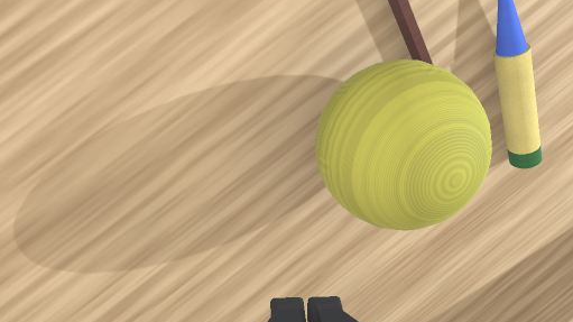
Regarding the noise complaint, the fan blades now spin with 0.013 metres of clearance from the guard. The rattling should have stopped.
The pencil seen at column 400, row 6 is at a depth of 0.203 metres.
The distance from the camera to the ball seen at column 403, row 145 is 0.165 metres.
